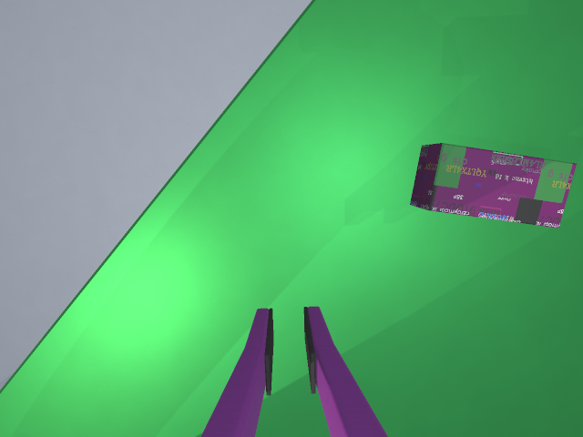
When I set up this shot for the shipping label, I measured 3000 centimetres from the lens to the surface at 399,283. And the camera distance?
About 22.6 centimetres, going by the photo. Is 3000 centimetres a typo?

